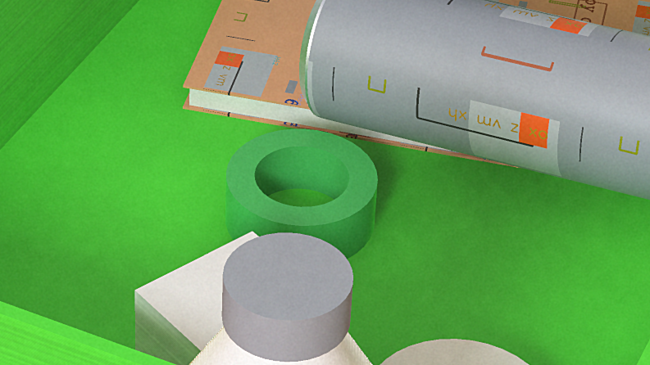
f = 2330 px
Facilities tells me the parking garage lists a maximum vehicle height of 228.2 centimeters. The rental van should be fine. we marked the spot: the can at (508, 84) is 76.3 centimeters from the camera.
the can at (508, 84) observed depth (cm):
76.3
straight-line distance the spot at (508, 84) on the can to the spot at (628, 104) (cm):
4.1
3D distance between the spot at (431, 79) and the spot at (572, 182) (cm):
7.7
